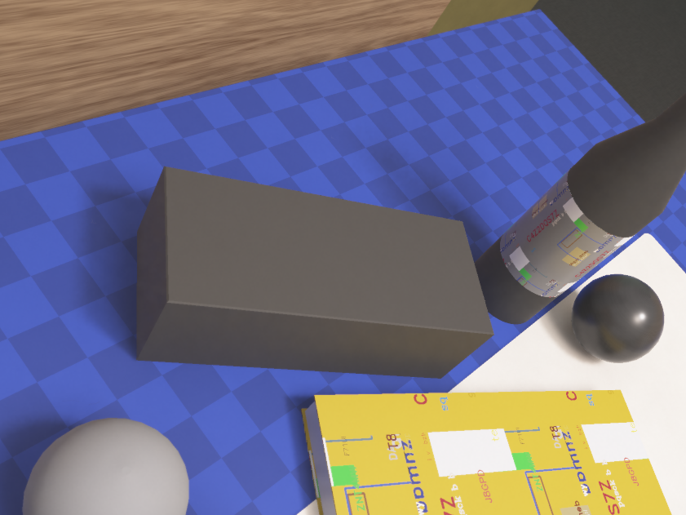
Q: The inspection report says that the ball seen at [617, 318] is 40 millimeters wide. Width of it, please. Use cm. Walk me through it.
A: Physical size ≈ 4.0 cm (given)
So the width is 4.0 cm.
